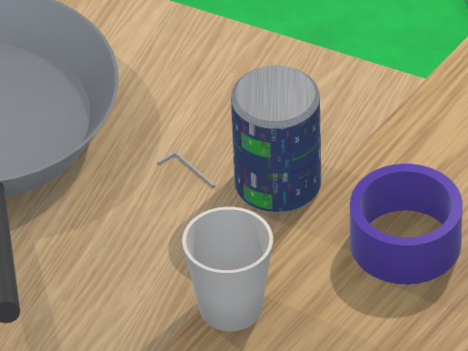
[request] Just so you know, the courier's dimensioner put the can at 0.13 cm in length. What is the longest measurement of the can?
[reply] About 0.13 m, going by the photo. Is 0.13 cm a typo?
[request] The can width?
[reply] 0.07 m.
